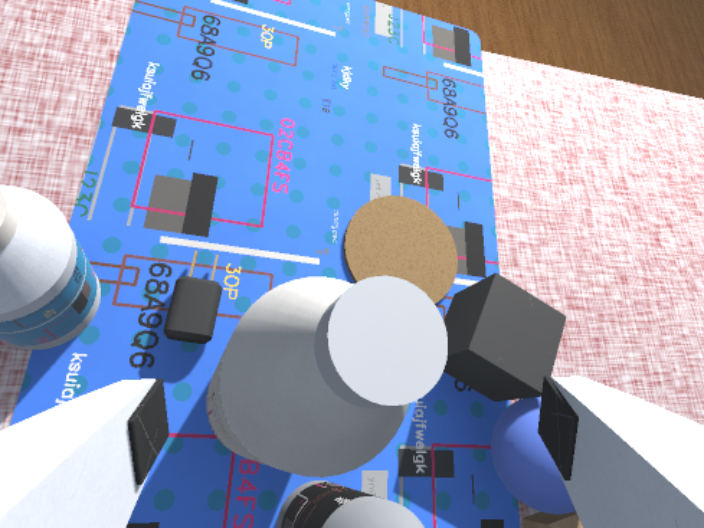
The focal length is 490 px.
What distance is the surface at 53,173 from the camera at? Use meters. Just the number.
0.3
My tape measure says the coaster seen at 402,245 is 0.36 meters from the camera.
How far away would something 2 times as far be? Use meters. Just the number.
0.72
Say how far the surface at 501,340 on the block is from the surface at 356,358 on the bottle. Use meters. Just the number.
0.21
